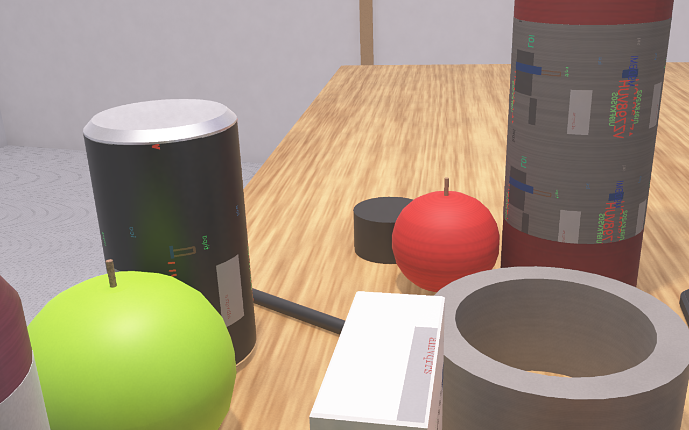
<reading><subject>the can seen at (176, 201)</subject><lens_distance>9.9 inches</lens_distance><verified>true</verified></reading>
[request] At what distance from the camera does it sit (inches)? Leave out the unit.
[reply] 9.9
